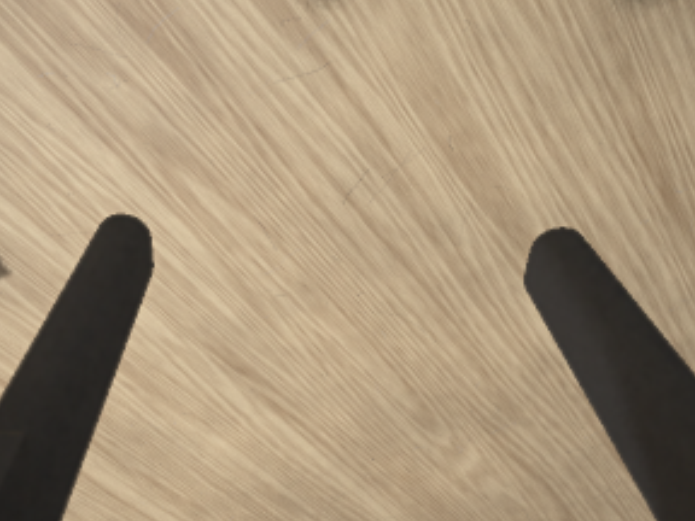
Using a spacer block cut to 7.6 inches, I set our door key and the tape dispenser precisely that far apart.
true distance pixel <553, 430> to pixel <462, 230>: 5.3 inches.
